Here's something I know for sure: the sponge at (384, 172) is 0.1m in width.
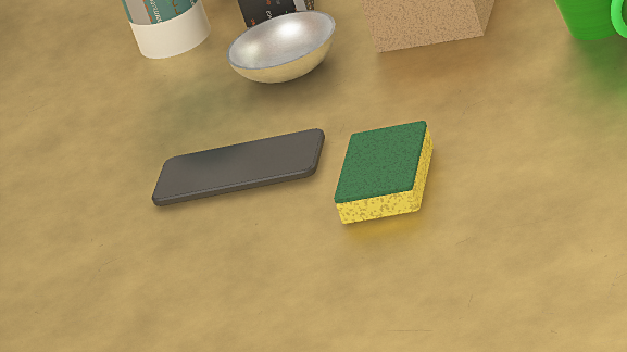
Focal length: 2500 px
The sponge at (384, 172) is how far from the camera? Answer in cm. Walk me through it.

Real size = 10.0 cm (as stated)
Opposite edges: (339, 180), (428, 164)
Apparent size = sqrt((428 - 339)**2 + (180 - 164)**2) = 90 px
Depth = focal length * real size / apparent size = 2500 * 10.0 / 90 = 277.8 cm
